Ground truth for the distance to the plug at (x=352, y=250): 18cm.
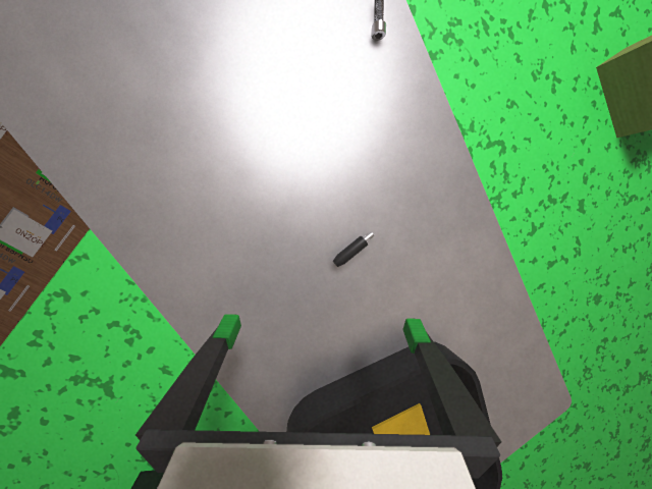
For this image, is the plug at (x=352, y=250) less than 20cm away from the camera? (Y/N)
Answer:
Y
